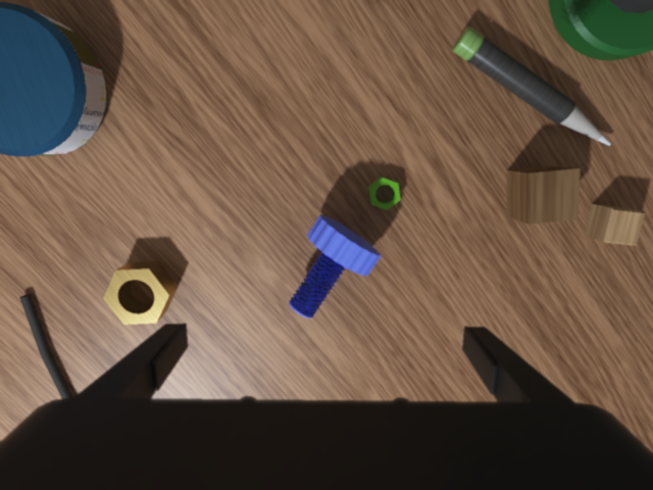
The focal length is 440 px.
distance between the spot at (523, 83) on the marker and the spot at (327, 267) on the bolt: 6.7 in
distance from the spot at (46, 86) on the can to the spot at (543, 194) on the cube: 11.9 in
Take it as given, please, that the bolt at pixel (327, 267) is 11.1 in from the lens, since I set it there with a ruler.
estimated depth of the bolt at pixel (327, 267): 11.1 in
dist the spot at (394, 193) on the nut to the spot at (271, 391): 6.9 in
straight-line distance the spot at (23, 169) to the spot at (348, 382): 10.8 in
